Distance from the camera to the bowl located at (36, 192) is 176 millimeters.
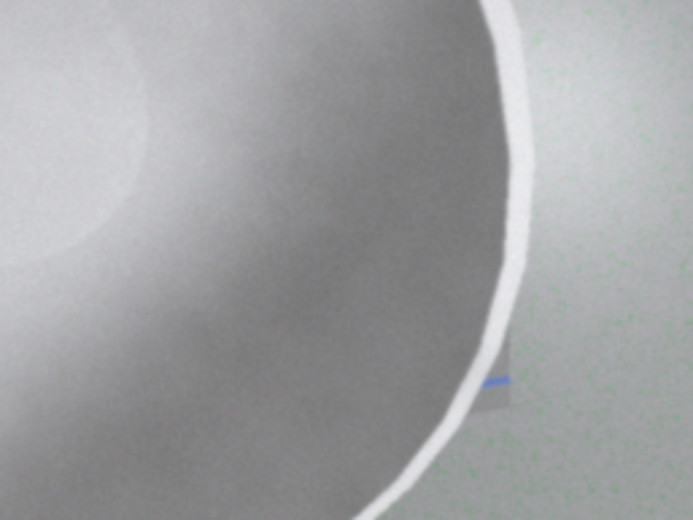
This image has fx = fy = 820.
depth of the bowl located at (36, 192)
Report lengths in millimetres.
176 millimeters
